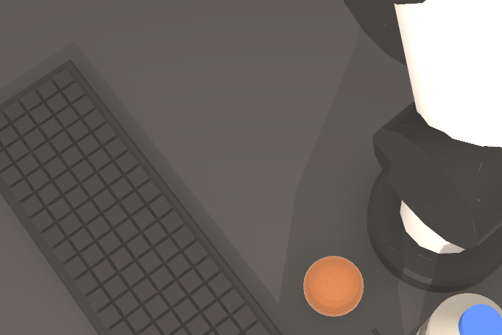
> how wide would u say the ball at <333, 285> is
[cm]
5.1
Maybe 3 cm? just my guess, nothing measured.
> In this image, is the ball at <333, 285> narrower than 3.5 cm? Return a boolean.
False
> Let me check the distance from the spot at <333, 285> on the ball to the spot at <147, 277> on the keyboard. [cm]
17.4
